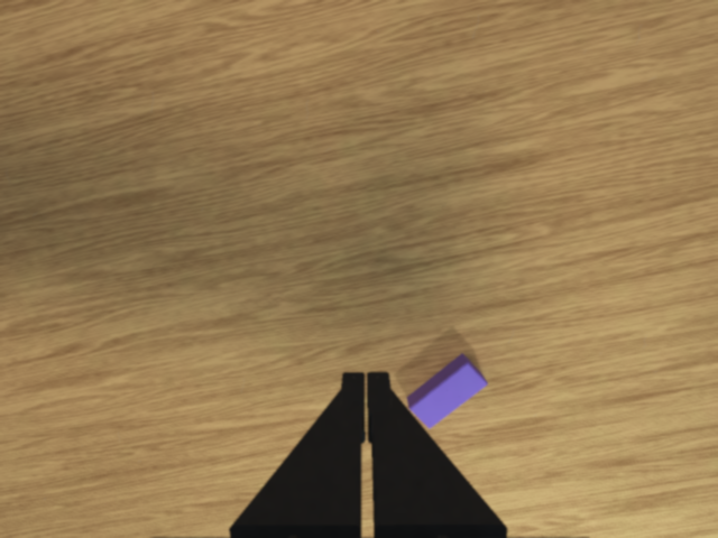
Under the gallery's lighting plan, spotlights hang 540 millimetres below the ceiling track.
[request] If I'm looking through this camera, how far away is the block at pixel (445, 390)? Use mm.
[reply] The depth is 308 millimetres.
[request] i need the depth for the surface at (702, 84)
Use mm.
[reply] Somewhere near 265 millimetres.
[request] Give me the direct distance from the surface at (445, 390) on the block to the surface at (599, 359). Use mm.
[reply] ~137 millimetres
